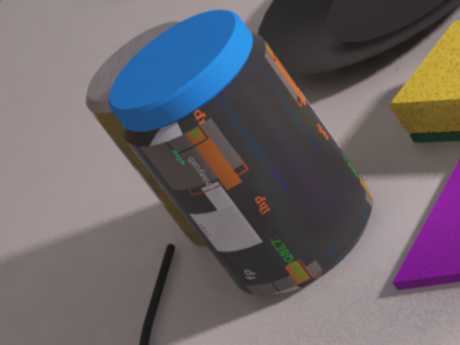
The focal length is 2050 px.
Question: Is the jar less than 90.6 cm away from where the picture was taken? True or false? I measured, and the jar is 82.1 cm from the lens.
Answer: true

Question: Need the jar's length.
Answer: approx. 12.1 cm

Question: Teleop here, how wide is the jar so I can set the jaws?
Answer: approx. 6.9 cm

